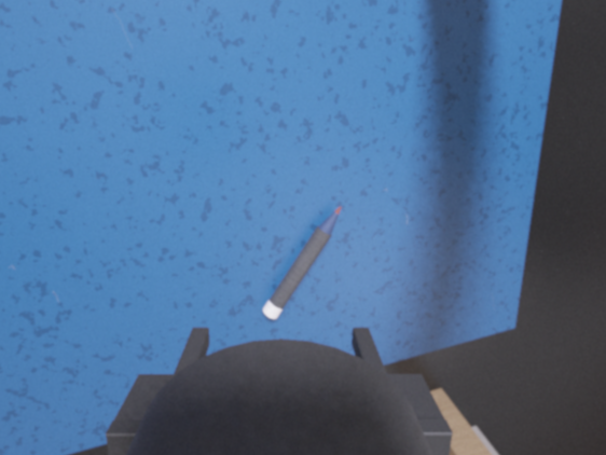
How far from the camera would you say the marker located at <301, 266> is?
16.8 inches
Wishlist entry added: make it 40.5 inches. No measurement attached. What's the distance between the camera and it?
16.8 inches
